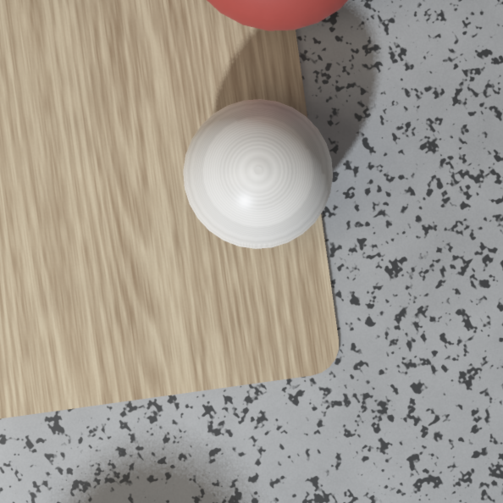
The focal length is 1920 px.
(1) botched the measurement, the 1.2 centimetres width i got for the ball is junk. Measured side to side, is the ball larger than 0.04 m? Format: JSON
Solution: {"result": true}
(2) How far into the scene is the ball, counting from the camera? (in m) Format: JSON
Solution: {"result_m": 0.701}
